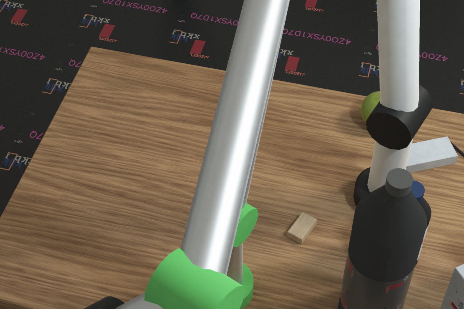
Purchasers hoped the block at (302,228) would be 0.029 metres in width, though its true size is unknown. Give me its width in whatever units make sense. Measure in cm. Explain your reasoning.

Distance from the camera ≈ 130.1 cm
Edge pixels: (294, 222), (309, 233)
Size in the image = √((309 − 294)² + (233 − 222)²) = 19 px
Focal length ≈ 860 px
Real size = distance from the camera × size in the image ÷ focal length = 130.1 × 19 ÷ 860 = 2.9 cm
